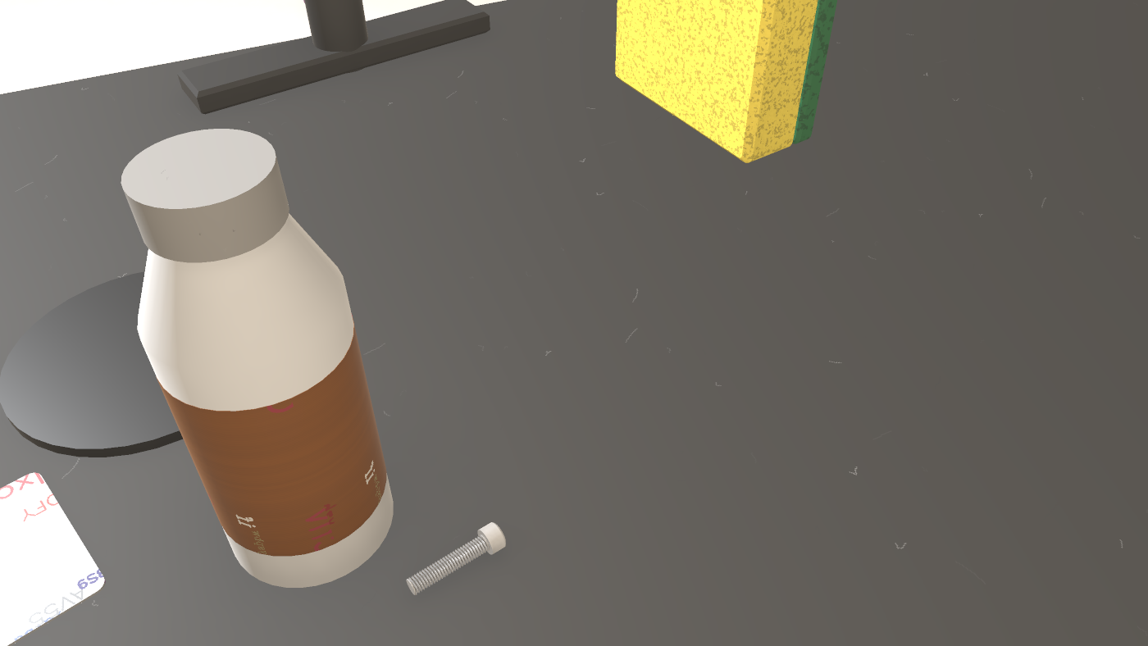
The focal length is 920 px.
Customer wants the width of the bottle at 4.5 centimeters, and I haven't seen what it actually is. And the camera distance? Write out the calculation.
Real size: about 4.4 cm
Endpoints: (165, 395), (352, 316)
Size in pixels = sqrt((352 - 165)^2 + (395 - 316)^2) = 203 px
Distance = focal length * real size / size in pixels = 920 * 4.4 / 203 = 19.9 cm
